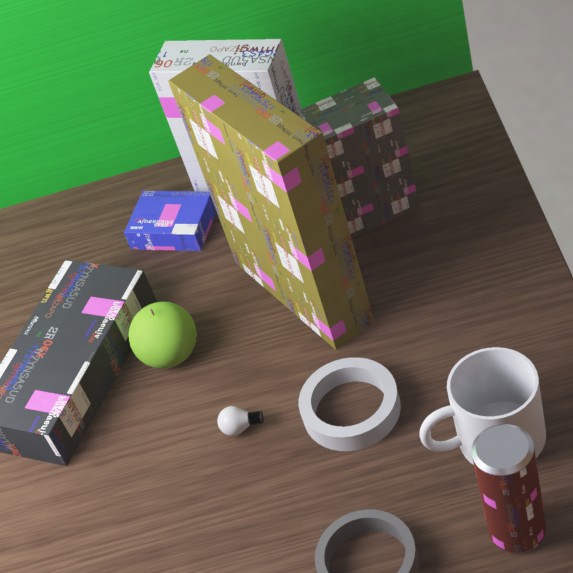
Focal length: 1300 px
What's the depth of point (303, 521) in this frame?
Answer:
approximately 49.5 in
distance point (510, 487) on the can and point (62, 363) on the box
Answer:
approximately 20.9 in
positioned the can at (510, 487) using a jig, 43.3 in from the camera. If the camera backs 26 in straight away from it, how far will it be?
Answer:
69.3 in
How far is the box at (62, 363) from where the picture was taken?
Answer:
approximately 54.9 in
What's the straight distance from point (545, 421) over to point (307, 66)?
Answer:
approximately 26.4 in
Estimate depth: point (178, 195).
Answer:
approximately 62.3 in
